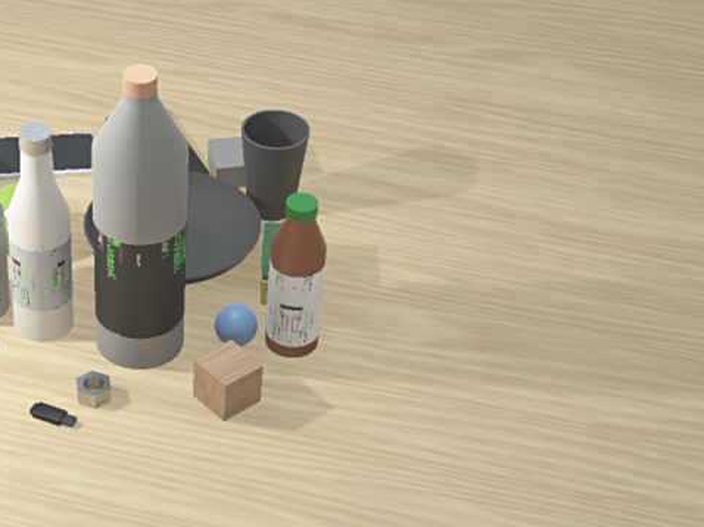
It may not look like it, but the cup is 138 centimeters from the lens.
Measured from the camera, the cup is 138 centimeters away.
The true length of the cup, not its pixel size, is 8 centimeters.
